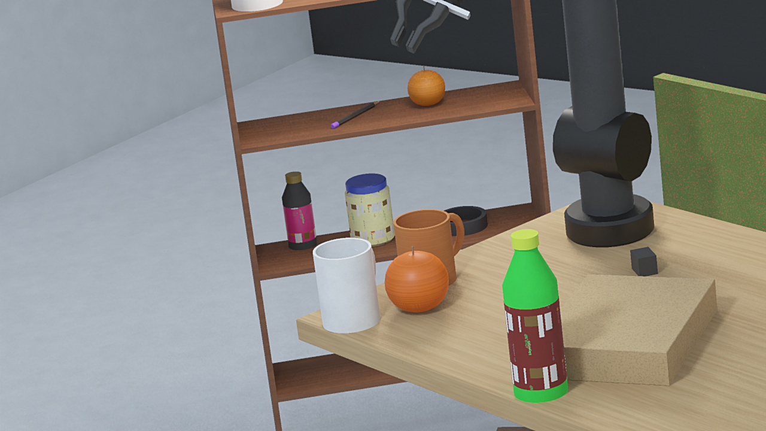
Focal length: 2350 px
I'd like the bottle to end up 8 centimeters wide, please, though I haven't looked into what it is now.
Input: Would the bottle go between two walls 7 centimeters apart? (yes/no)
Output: Yes
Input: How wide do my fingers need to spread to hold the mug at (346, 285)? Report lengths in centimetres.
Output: 7 centimeters
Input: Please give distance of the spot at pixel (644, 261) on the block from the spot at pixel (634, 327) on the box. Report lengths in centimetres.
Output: 25 centimeters
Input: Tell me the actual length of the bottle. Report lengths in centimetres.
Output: 20 centimeters
